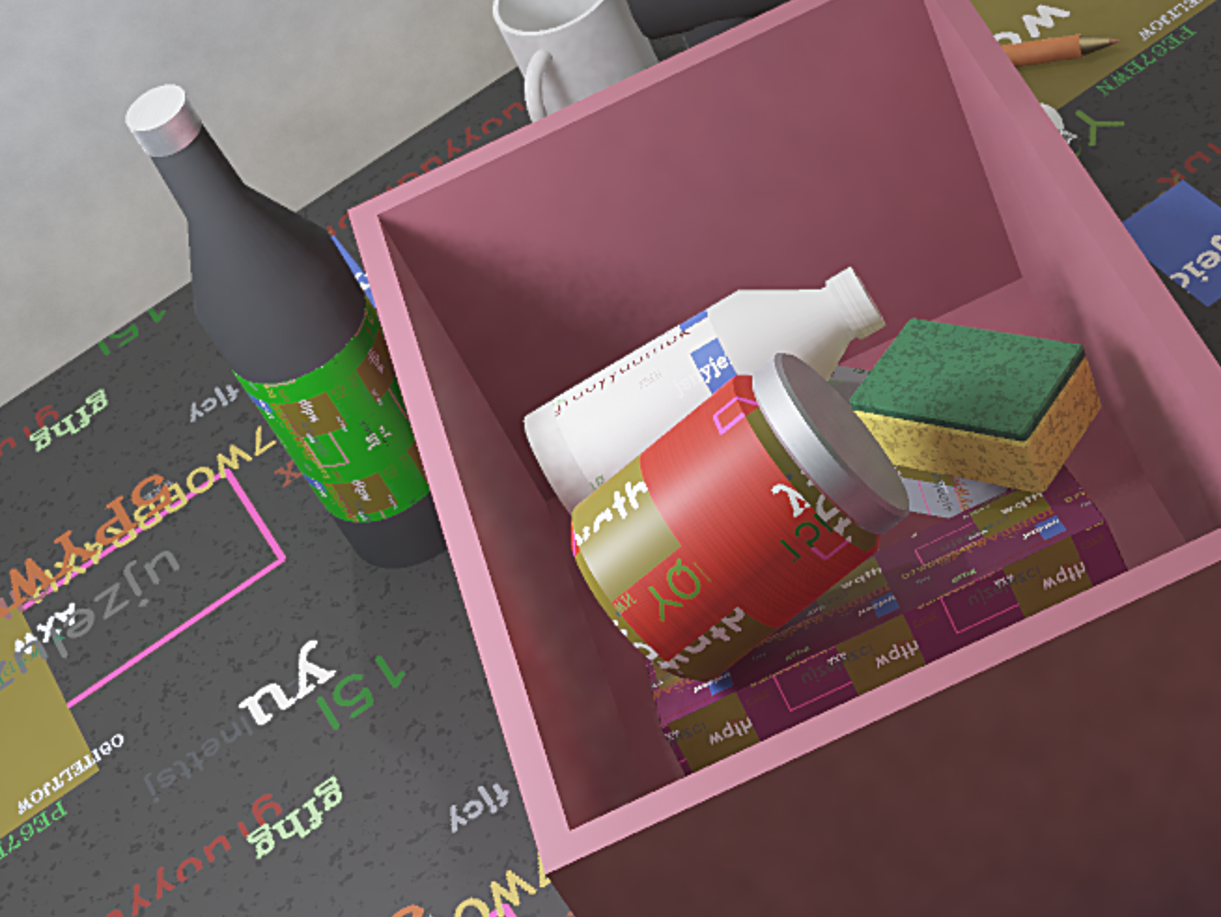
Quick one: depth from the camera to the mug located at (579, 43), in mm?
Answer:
~1489 millimeters
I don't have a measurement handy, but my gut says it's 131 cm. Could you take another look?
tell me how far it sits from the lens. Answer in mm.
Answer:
~1489 millimeters
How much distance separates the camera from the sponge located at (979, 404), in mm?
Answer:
~1048 millimeters
